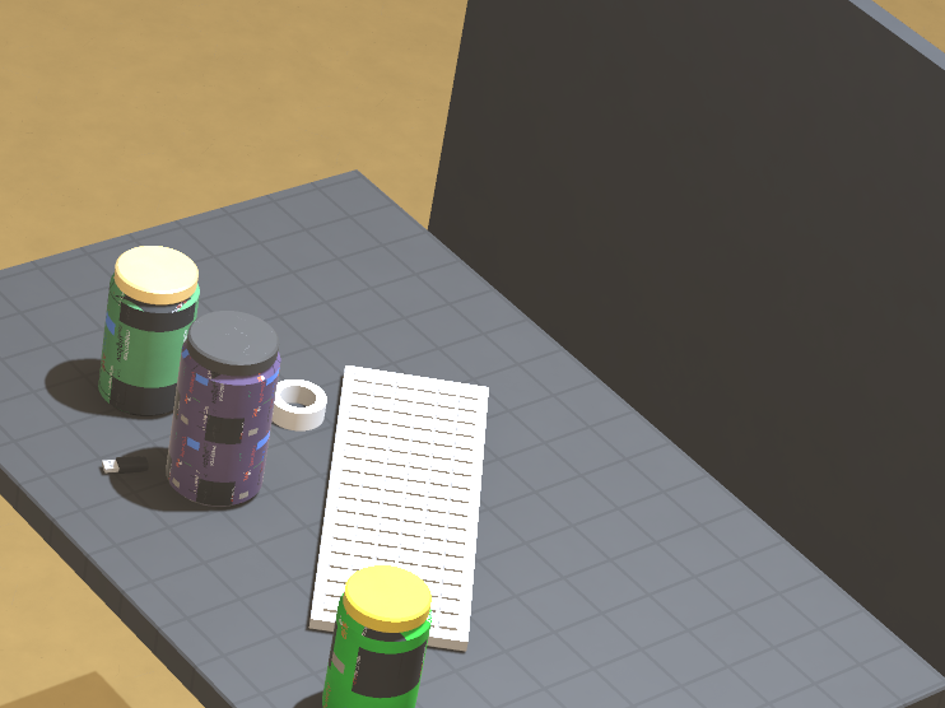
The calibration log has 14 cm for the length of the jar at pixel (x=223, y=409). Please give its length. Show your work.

Real span = 14.0 cm, as given
There's nothing to calculate: the length is 14.0 cm.
